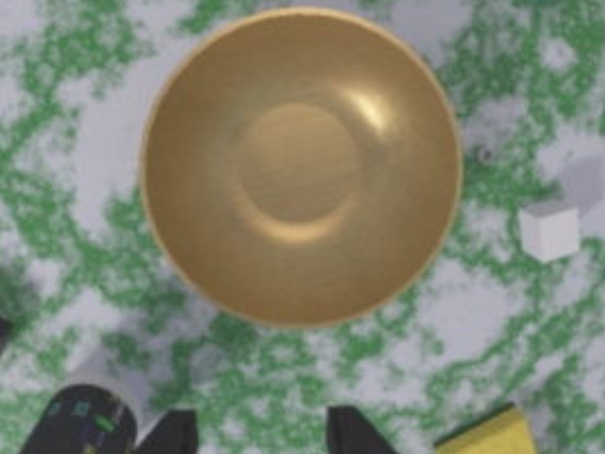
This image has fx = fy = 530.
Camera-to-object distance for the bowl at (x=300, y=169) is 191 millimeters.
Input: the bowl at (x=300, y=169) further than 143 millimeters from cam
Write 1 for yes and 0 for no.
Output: 1
